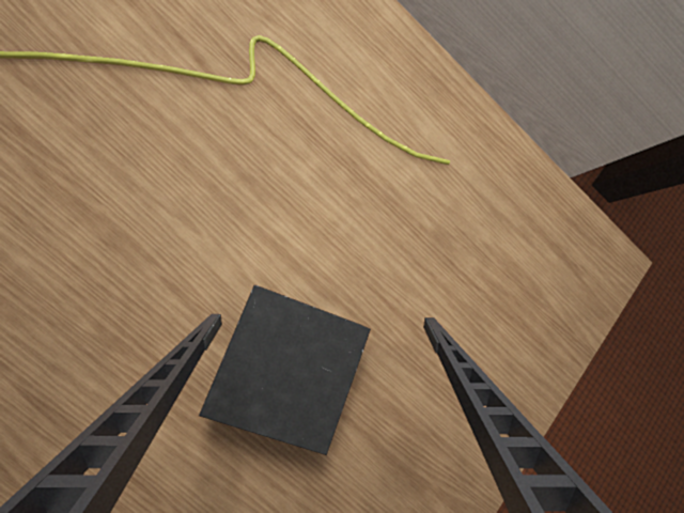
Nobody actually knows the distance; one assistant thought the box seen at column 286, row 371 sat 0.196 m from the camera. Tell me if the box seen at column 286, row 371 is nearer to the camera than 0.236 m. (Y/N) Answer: Y
